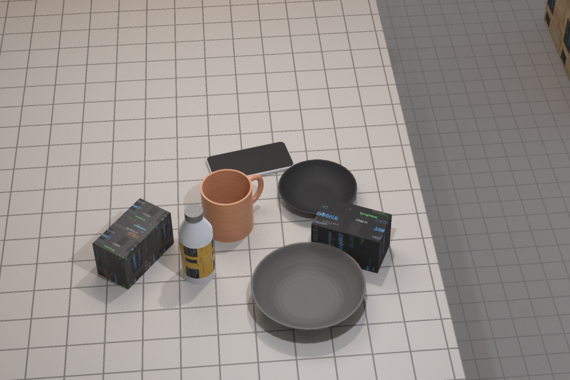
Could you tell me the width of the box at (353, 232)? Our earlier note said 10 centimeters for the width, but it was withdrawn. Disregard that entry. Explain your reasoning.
Distance ≈ 190.5 cm
Endpoints: (345, 252), (358, 205)
Apparent span = √((358 - 345)² + (252 - 205)²) = 49 px
Focal length ≈ 1150 px
Physical span = distance × apparent span / focal length = 190.5 × 49 / 1150 = 8.1 cm
